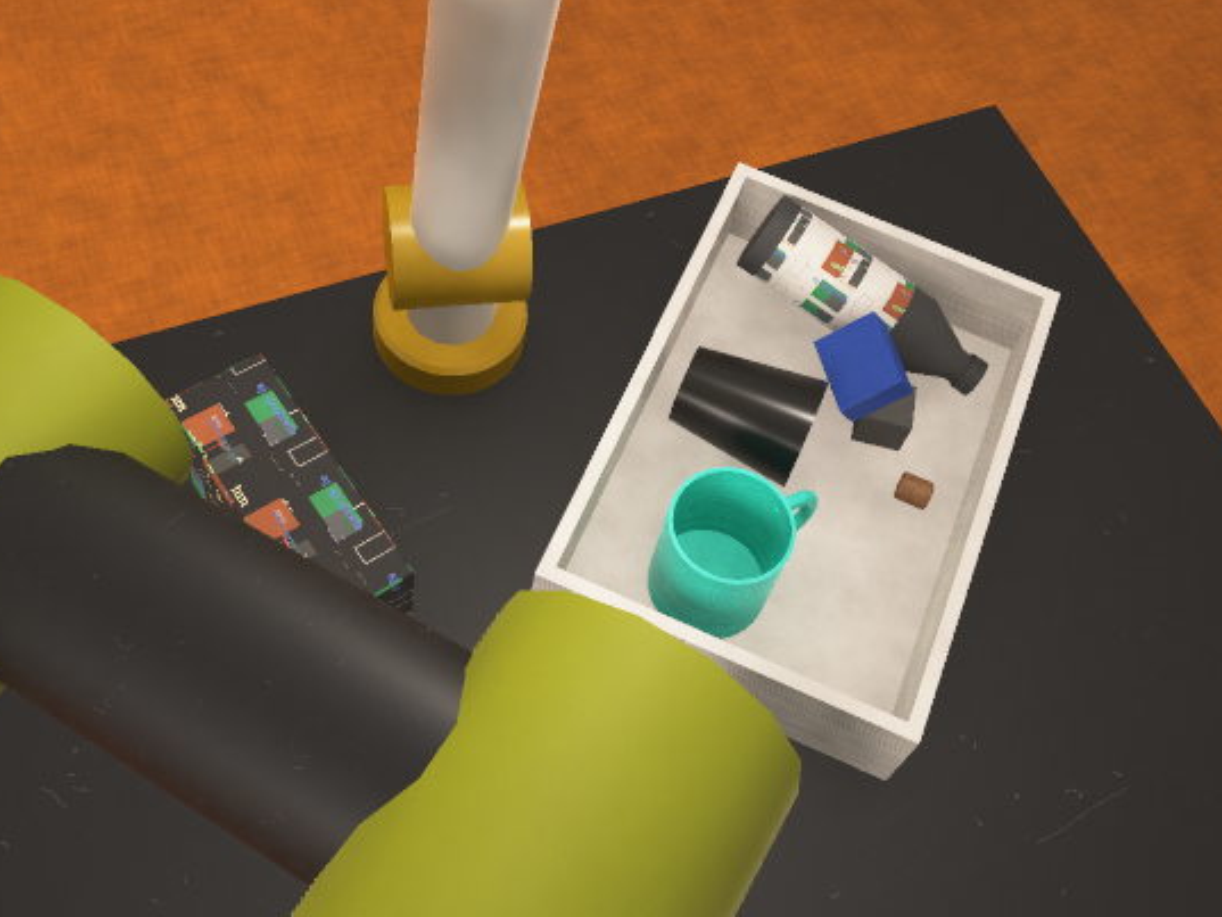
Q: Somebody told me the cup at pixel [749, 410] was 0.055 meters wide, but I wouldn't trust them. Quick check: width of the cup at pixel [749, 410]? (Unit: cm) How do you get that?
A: Depth ~ 106.9 cm
Edges: (684, 382), (807, 435)
Apparent size = sqrt((807 - 684)**2 + (435 - 382)**2) = 134 px
Focal length ~ 1550 px
Real size = depth * apparent size / focal length = 106.9 * 134 / 1550 = 9.2 cm
